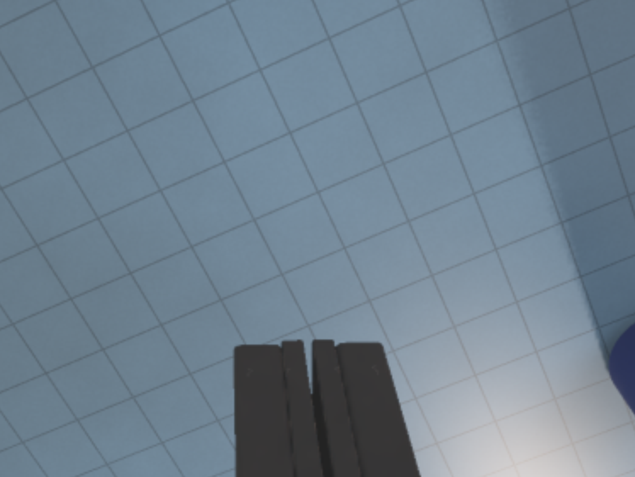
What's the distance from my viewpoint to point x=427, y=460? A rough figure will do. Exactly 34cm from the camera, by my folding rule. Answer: 34cm from the camera.
